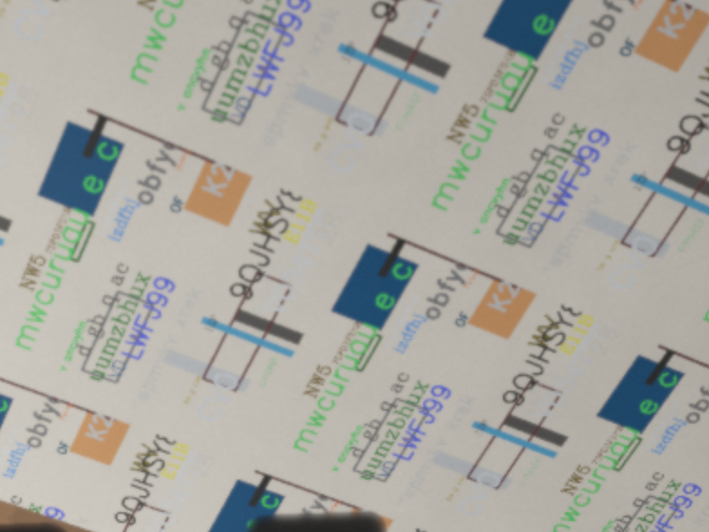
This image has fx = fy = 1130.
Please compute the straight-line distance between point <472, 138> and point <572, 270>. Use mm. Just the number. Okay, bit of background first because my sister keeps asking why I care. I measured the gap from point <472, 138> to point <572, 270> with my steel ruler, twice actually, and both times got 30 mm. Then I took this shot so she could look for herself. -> 30
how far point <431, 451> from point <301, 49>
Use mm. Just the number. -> 79
